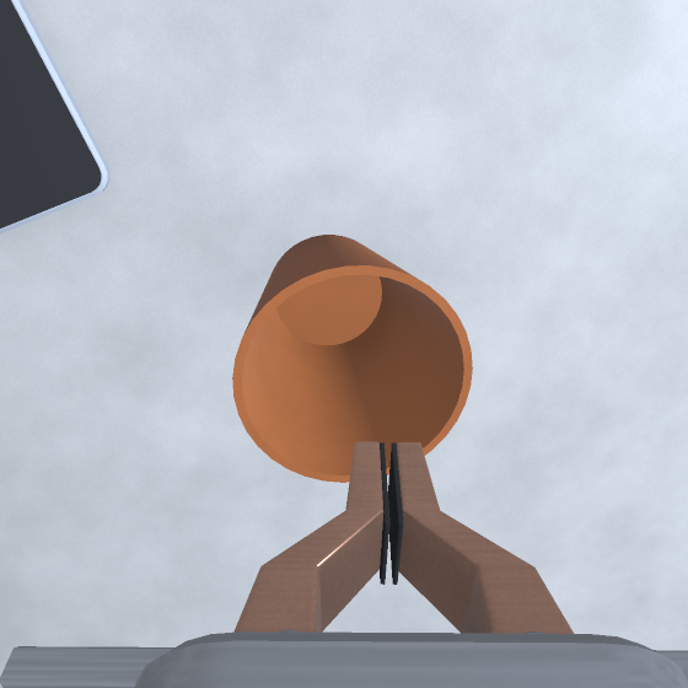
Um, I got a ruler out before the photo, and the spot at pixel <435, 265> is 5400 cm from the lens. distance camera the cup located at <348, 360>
Its depth is about 28 cm.

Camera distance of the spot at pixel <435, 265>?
5400 cm can't be right. It looks like about 28.8 cm.

